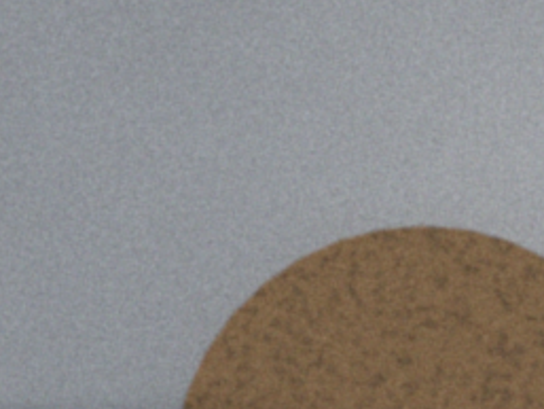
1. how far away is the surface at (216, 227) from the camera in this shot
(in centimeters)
18.9
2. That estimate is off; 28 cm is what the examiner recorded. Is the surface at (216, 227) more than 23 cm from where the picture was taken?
yes
